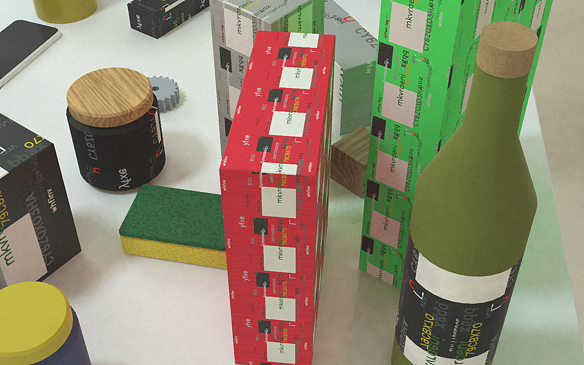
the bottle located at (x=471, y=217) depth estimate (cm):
47
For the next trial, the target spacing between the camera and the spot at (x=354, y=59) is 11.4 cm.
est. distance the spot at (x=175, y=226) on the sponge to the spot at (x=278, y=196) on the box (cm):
22.2
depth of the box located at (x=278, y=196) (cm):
49.9
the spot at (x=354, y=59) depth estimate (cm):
79.8
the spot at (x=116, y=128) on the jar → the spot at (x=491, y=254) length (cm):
38.1
